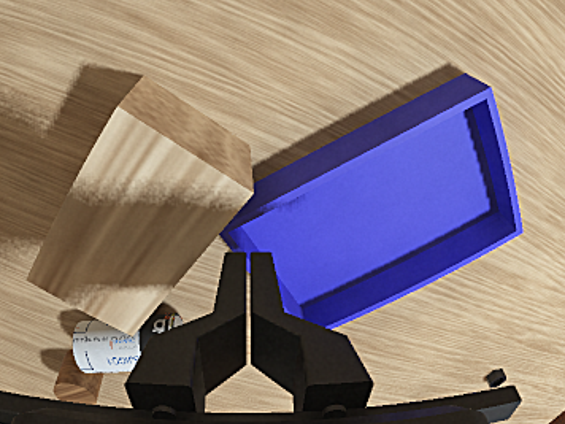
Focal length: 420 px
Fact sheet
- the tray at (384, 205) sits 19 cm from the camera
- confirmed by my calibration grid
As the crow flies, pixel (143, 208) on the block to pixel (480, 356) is 26 cm.
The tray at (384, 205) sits 19 cm from the camera.
